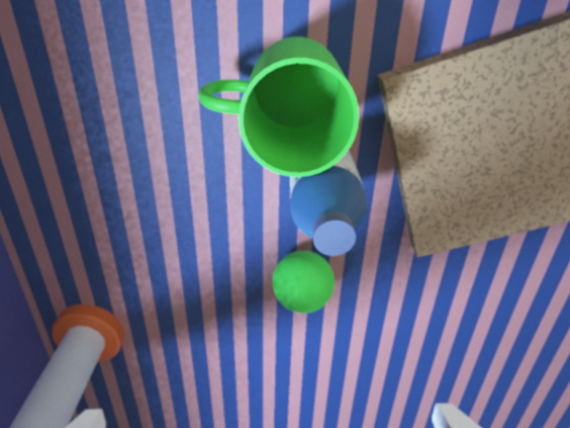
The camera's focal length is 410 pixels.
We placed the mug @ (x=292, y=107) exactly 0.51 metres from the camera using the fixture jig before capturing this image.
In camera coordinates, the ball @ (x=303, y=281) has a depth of 0.55 metres.
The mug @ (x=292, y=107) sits 0.51 metres from the camera.
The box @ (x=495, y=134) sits 0.5 metres from the camera.
